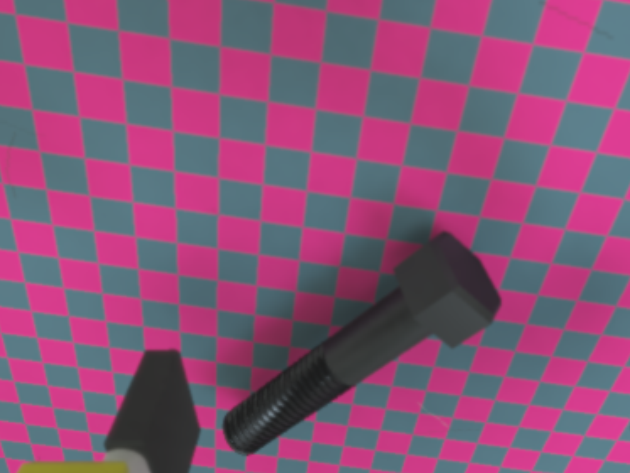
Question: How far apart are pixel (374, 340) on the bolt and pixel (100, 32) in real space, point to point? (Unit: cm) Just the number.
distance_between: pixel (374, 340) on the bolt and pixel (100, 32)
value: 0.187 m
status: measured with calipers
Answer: 18.7

